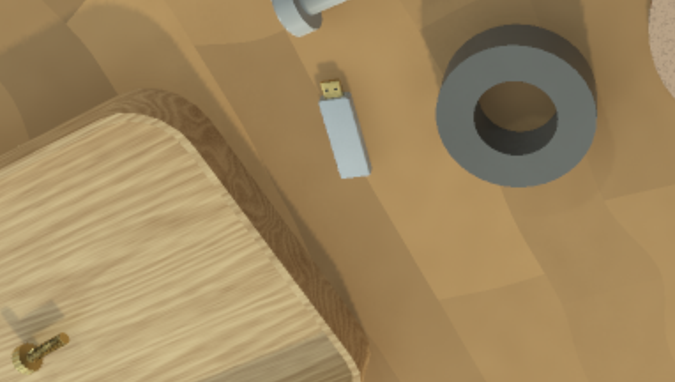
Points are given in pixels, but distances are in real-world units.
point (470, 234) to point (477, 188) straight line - 23 mm.
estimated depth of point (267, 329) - 514 mm.
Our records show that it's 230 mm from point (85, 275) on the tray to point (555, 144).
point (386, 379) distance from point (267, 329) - 60 mm.
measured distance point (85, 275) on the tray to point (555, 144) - 230 mm.
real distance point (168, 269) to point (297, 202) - 73 mm.
